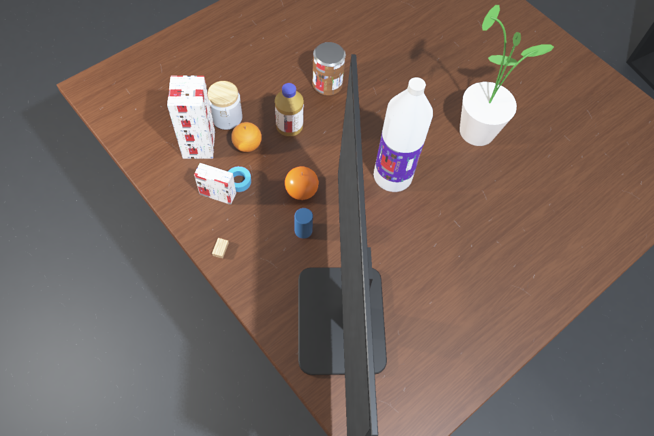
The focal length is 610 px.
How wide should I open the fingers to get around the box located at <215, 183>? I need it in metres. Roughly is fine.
Roughly 0.1 meters

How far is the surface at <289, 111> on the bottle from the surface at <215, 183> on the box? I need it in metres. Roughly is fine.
Roughly 0.2 meters

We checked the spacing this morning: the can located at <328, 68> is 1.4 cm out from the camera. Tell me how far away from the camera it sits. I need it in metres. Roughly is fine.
That 1.4 cm doesn't fit this picture. I'd estimate 1.4 meters.

